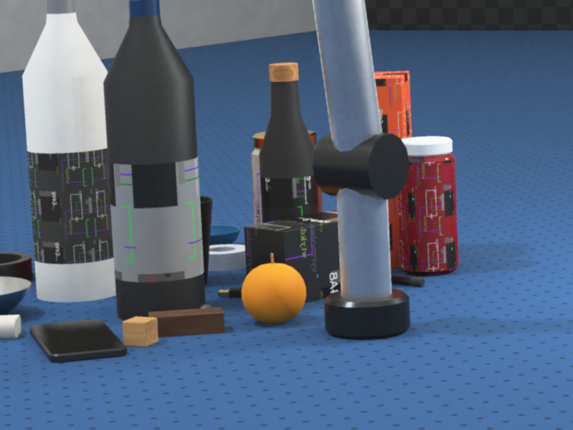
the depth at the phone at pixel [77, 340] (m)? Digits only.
1.93

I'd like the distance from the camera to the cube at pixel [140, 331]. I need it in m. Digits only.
1.93

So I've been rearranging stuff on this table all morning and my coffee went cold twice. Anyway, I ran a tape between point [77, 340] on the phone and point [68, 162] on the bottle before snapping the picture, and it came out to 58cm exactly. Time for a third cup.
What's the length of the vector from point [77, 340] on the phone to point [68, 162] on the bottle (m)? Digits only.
0.58

